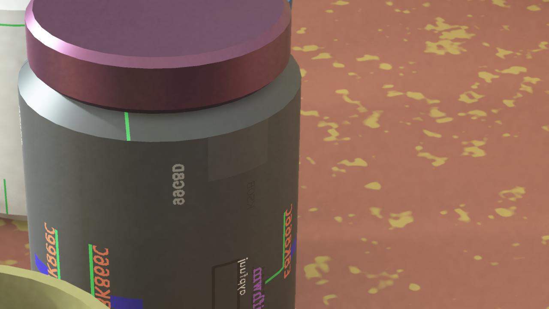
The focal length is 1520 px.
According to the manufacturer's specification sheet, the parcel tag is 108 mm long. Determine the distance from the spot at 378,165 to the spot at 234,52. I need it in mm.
roughly 242 mm
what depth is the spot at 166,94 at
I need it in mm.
360 mm or so.
